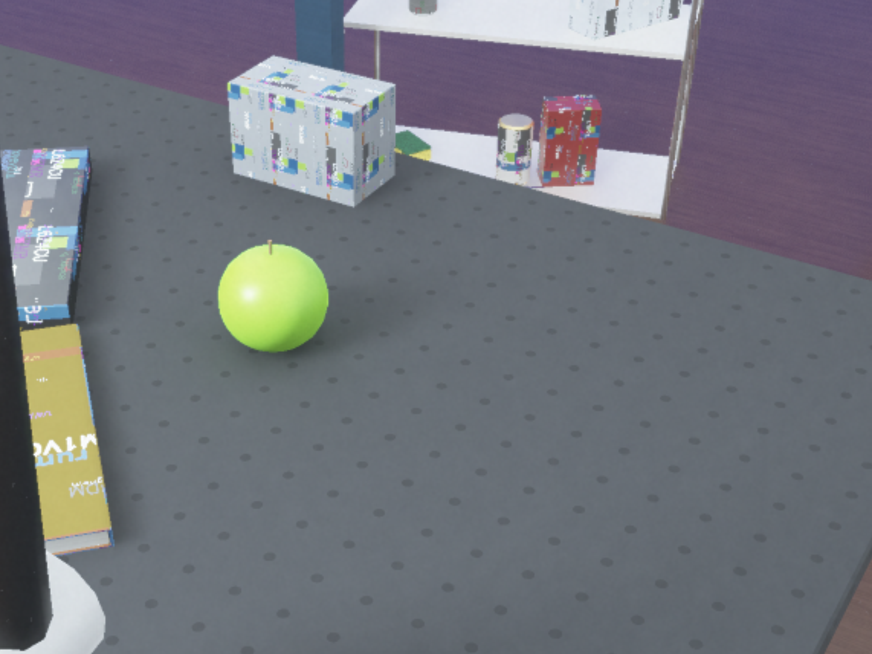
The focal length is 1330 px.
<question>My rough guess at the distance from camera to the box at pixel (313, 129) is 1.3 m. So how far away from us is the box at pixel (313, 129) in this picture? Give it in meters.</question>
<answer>Estimated at 1.054 m.</answer>
